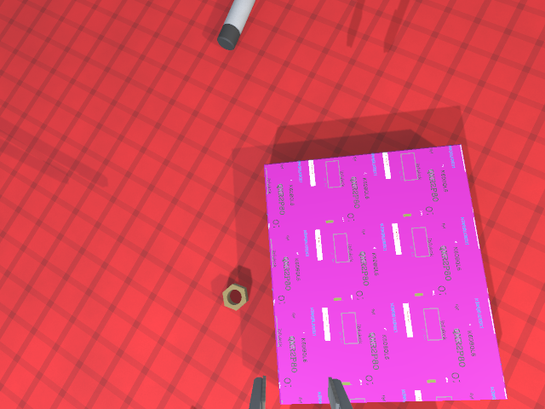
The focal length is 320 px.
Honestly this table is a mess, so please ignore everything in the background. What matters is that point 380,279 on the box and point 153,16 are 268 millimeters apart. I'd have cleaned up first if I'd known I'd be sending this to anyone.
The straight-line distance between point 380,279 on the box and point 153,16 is 268 millimeters.
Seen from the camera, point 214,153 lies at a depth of 235 millimeters.
